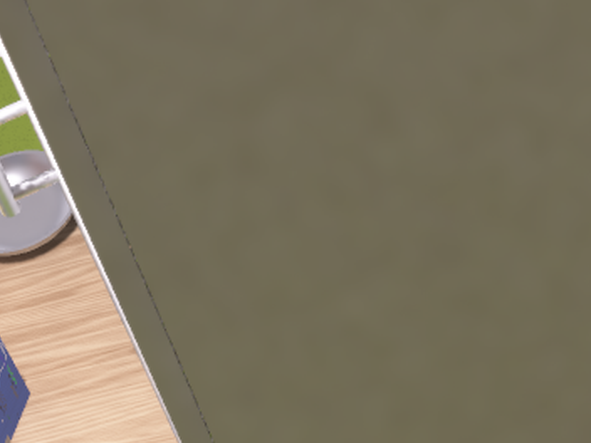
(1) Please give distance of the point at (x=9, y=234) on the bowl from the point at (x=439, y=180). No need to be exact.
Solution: 25 in
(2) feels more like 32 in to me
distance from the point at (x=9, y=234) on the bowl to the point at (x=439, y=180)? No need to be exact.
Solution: 25 in
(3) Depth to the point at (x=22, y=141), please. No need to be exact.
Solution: 95 in
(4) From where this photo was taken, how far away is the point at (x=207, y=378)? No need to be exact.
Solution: 36 in
